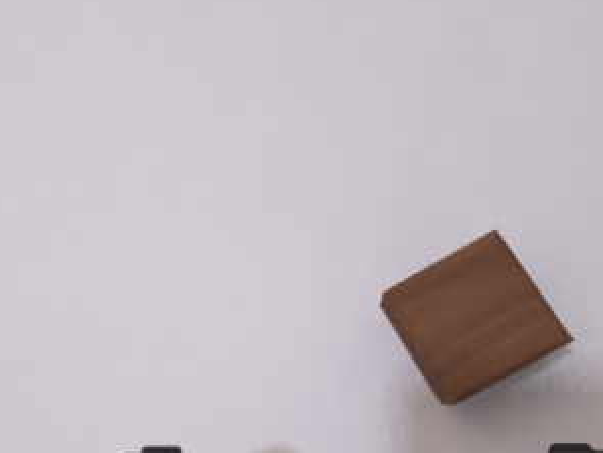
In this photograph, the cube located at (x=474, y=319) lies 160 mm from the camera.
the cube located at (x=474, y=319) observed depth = 160 mm
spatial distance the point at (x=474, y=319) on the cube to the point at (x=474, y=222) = 41 mm
